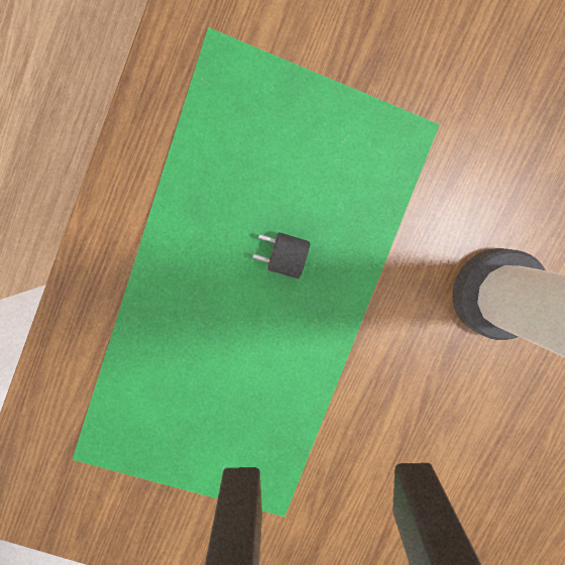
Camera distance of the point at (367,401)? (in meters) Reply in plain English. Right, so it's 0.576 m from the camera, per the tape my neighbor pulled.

The scene depth at the point at (367,401) is 0.576 m.

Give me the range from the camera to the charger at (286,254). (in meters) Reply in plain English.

Measured from the camera, the charger at (286,254) is 0.497 m away.

